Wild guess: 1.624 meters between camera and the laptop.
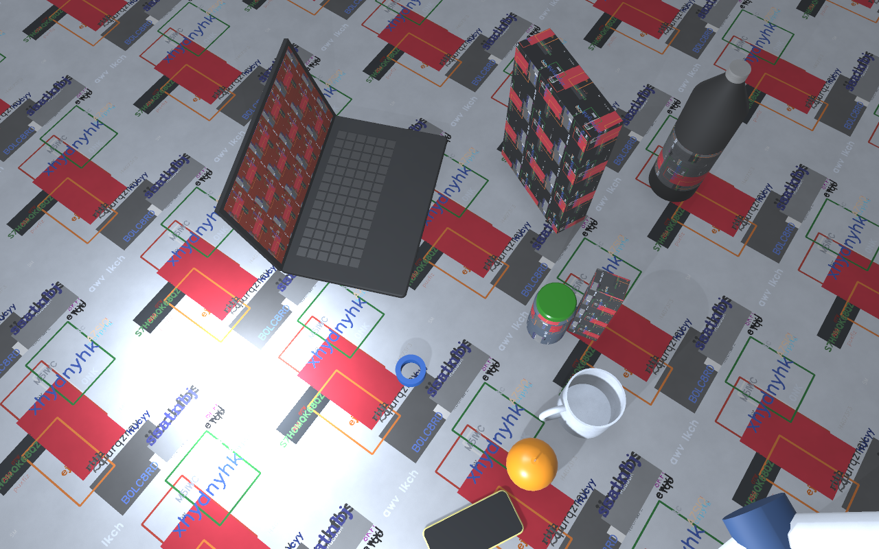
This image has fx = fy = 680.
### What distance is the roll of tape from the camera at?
The roll of tape is at a depth of 1.108 meters.

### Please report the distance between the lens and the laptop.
The distance from the camera to the laptop is 1.238 meters.

